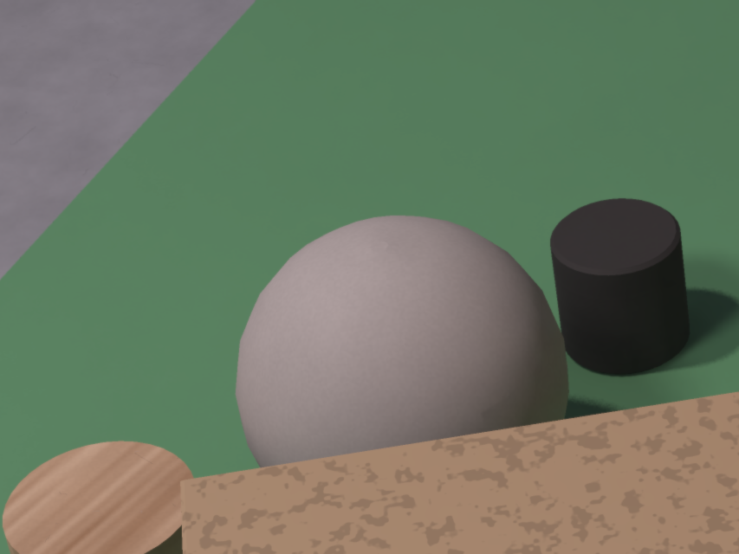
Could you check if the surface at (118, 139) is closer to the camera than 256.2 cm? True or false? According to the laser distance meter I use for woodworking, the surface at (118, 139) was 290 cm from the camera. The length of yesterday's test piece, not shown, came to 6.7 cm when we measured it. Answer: False.
